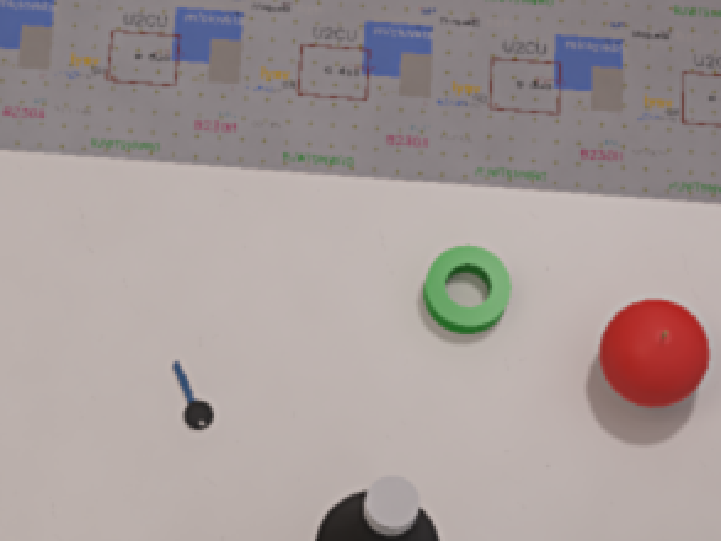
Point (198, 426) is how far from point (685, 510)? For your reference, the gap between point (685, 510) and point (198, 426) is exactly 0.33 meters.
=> 0.33 meters
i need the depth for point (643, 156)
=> 2.65 meters
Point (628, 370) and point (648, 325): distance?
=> 0.03 meters
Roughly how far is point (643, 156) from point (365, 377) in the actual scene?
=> 0.98 meters
